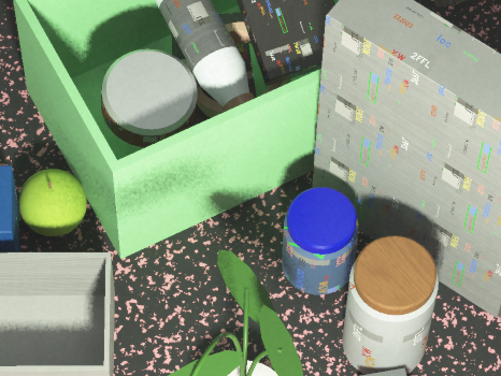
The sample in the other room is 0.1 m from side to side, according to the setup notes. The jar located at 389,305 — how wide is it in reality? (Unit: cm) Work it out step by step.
Distance ≈ 192.3 cm
Edges: (347, 300), (432, 311)
Size in the image = √((432 - 347)² + (311 - 300)²) = 86 px
Focal length ≈ 2260 px
True size = distance · size in the image / focal length = 192.3 · 86 / 2260 = 7.3 cm
